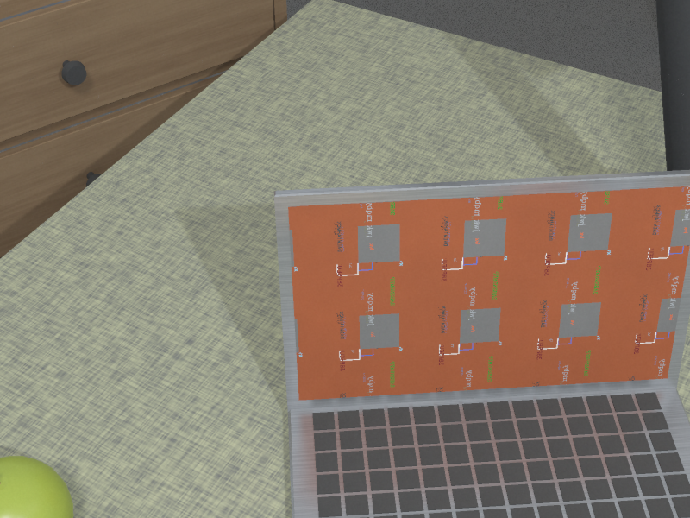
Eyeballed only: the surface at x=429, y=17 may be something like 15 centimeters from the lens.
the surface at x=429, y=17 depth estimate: 269 centimeters
